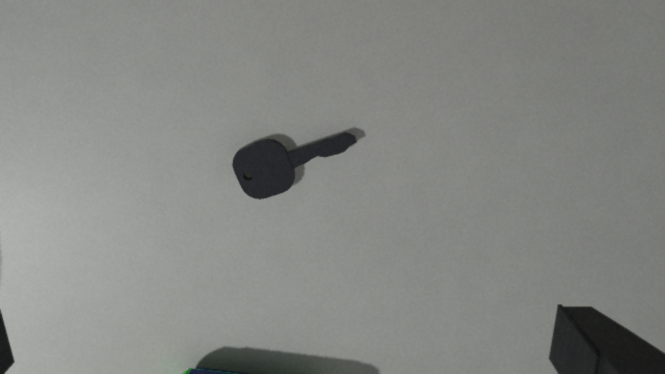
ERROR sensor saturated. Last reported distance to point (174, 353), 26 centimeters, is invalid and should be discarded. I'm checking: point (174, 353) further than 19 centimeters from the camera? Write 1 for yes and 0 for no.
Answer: 1
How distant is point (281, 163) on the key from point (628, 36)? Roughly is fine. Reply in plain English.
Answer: It's about 13 centimeters.
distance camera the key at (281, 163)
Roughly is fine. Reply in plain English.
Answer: 20 centimeters or so.
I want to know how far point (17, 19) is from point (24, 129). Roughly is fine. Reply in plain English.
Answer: Somewhere around 4 centimeters.
